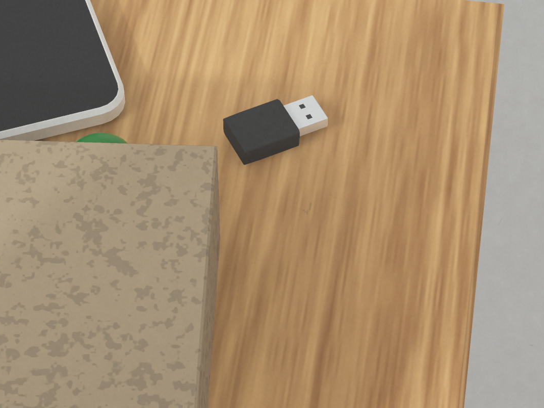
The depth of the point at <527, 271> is 163.2 cm.
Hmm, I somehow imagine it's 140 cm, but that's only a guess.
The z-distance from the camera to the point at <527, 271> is 163.2 cm.
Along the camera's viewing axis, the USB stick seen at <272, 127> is 68.4 cm out.
